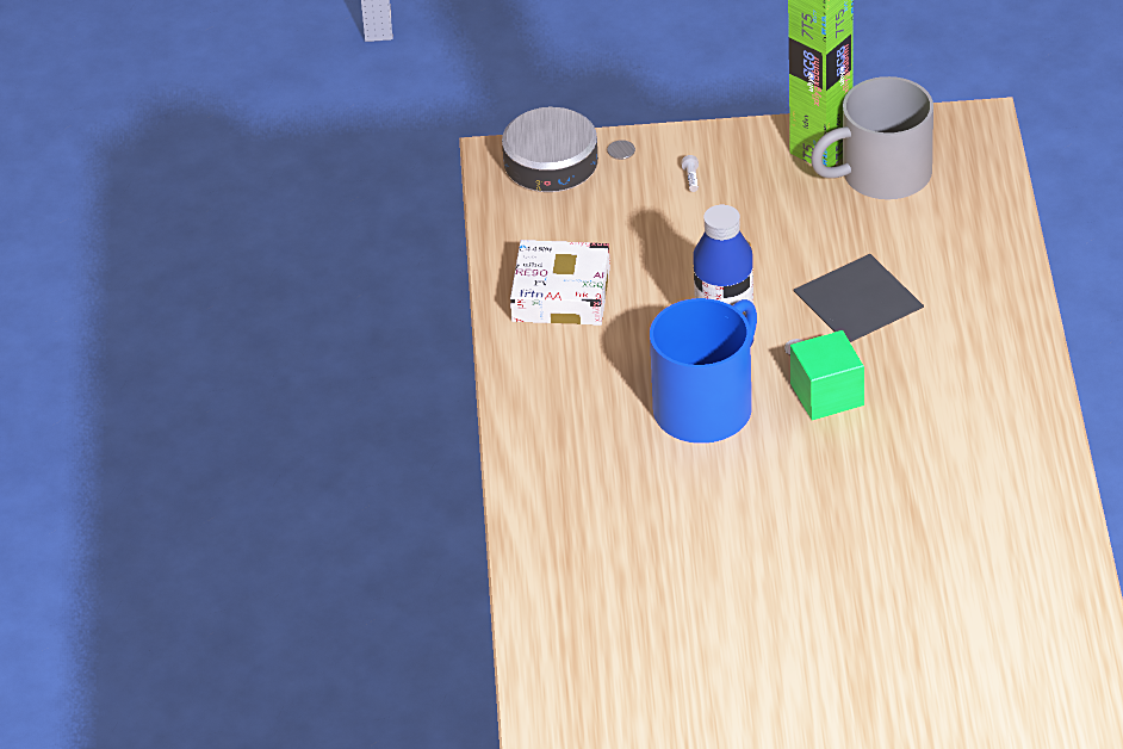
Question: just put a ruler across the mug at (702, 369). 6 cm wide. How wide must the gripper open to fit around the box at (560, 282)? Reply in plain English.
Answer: 6 cm wide.

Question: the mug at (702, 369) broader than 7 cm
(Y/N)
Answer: N

